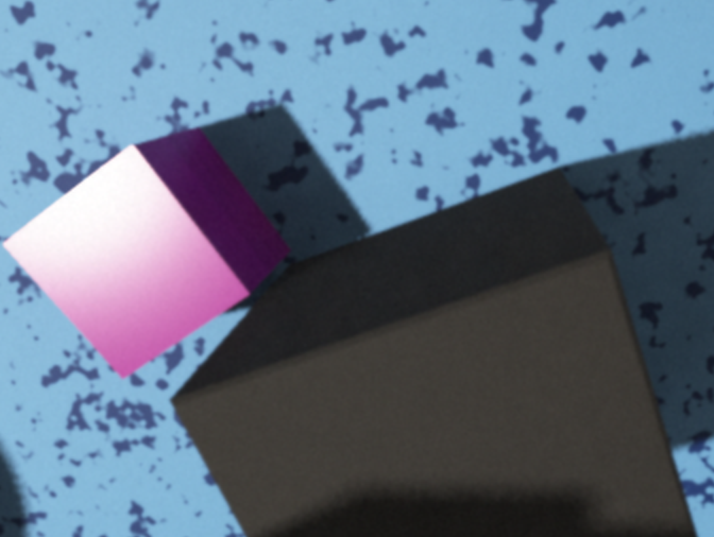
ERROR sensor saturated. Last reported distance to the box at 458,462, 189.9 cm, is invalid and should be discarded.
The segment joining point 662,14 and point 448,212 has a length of 5.6 cm.
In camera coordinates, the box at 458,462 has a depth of 9.8 cm.
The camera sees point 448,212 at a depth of 15.1 cm.
